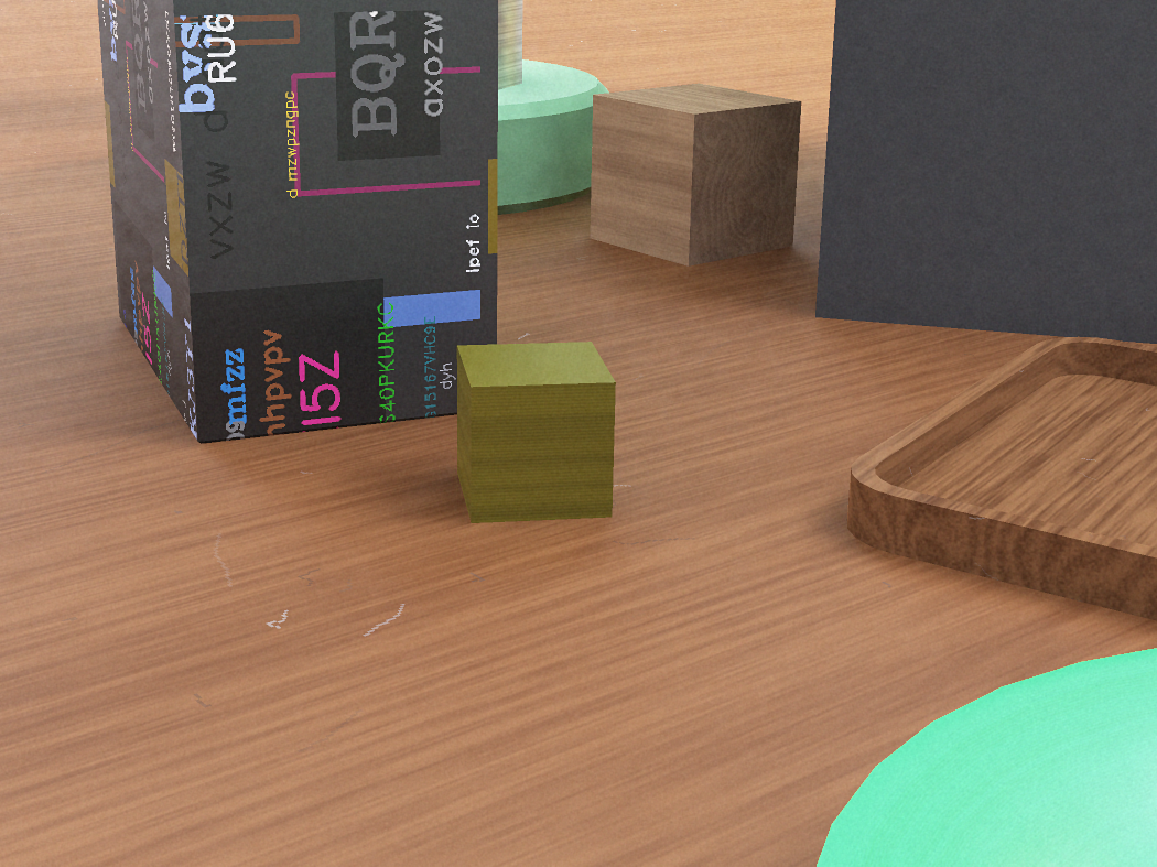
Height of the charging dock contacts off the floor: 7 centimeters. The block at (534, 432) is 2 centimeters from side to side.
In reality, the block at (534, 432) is 2 centimeters wide.
